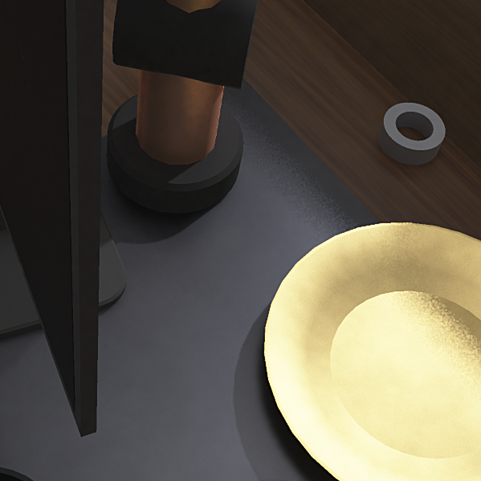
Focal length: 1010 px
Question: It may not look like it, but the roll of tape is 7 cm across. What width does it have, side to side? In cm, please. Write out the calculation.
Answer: Physical size ≈ 7.0 cm (as stated)
No estimate is needed, so the answer is 7.0 cm.
